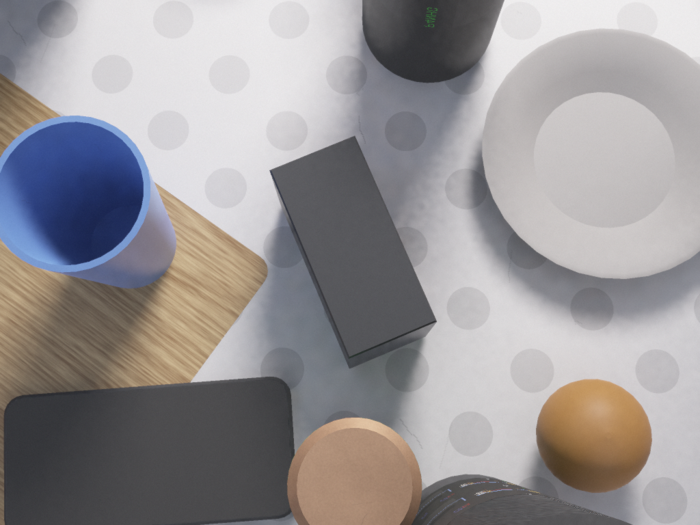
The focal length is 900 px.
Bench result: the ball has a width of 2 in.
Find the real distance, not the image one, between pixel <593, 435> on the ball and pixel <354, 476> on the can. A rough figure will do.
Approx. 5 in.
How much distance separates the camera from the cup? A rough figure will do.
Approx. 17 in.
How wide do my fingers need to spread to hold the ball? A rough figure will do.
2 in.
